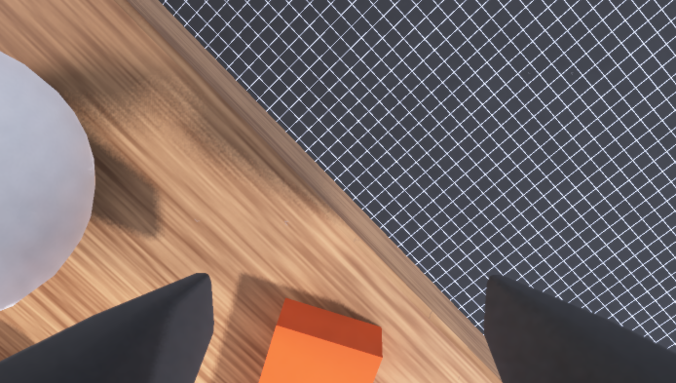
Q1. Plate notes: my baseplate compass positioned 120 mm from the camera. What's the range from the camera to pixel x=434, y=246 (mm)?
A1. 830 millimetres.

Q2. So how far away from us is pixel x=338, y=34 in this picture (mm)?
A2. 743 millimetres.

